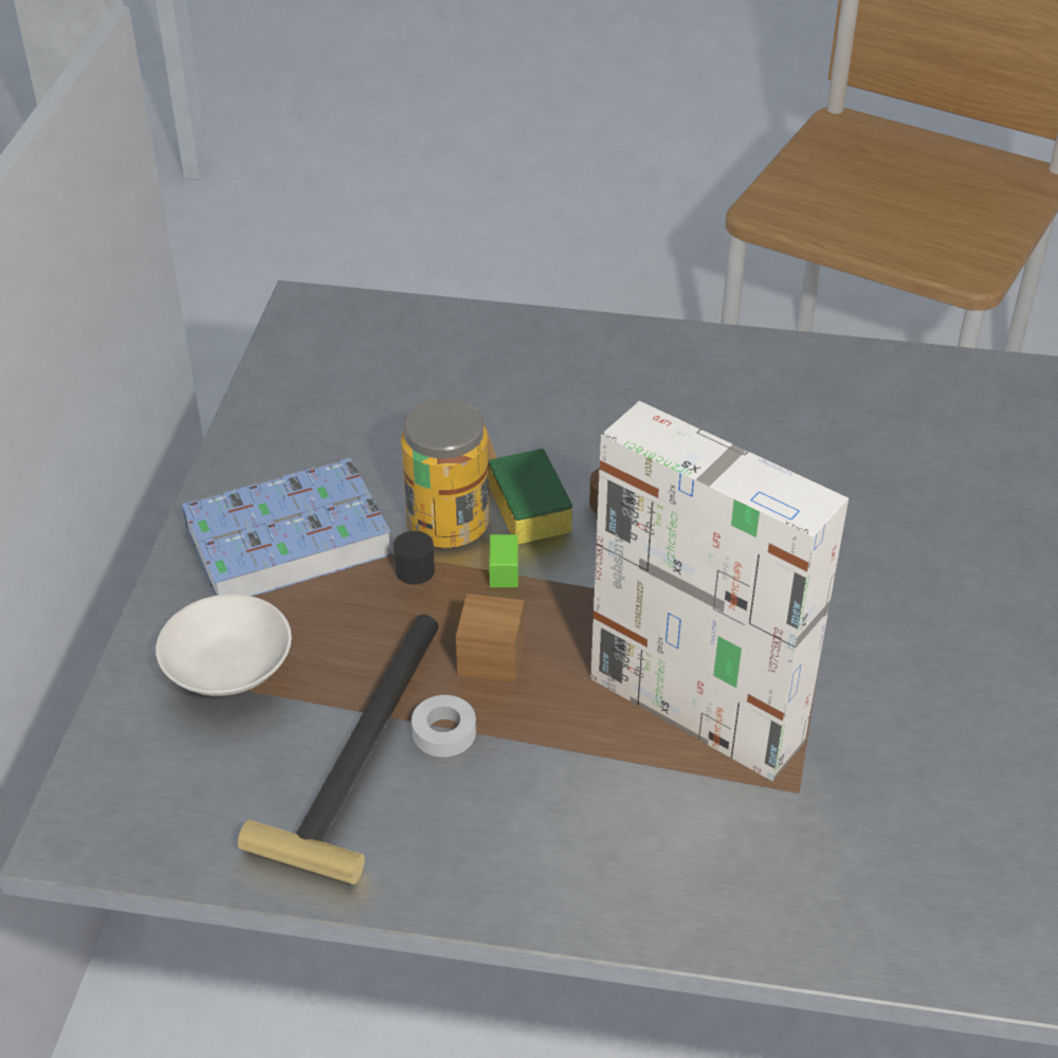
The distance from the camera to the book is 1.74 metres.
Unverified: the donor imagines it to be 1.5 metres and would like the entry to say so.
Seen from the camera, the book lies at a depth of 1.74 metres.
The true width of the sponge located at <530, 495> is 0.07 metres.
